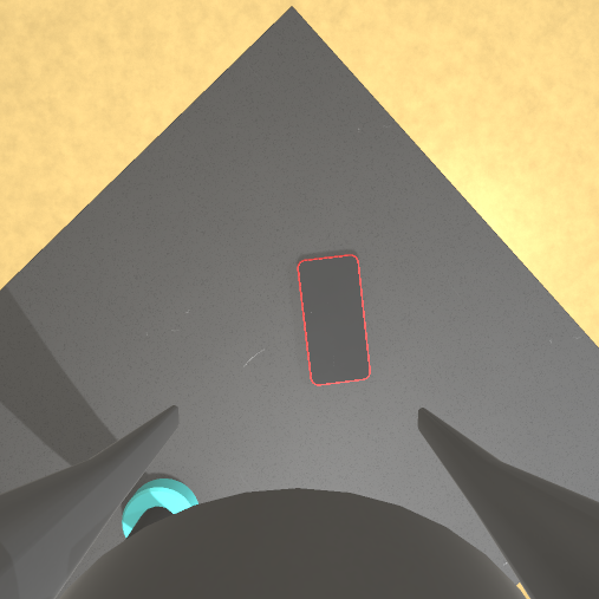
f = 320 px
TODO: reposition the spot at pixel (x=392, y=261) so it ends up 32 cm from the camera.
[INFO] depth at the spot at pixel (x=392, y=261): 40 cm
